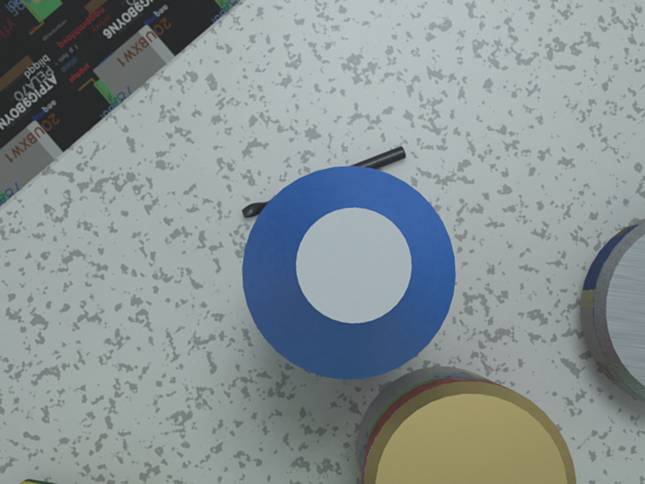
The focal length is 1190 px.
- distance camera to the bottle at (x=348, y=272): 31 centimeters
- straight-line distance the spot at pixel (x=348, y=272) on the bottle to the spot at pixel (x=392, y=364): 6.8 centimeters
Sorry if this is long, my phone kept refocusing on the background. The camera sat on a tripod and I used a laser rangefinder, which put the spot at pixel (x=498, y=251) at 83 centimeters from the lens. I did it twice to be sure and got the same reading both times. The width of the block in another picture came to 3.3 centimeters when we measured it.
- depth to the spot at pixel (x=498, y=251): 83 centimeters
